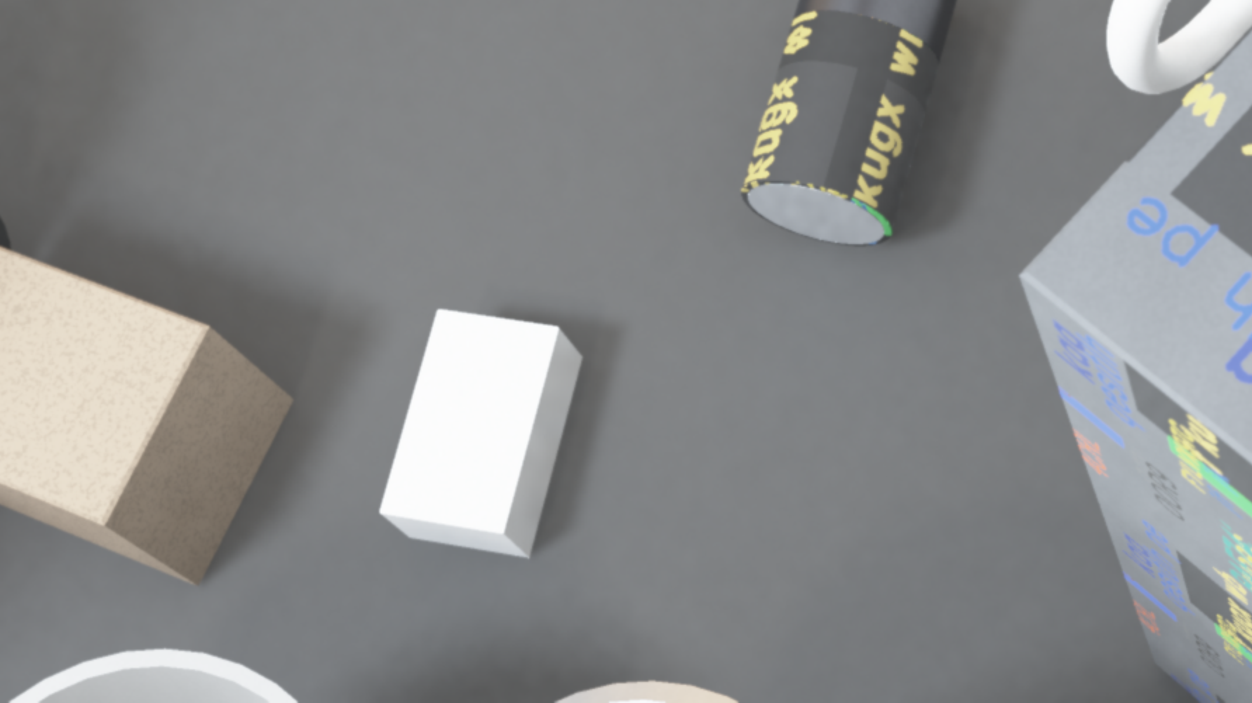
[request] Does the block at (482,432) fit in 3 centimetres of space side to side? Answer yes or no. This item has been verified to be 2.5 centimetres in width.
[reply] yes
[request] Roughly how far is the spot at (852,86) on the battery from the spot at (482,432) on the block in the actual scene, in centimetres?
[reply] A straight line from the spot at (852,86) on the battery to the spot at (482,432) on the block would be 8.3 centimetres long.
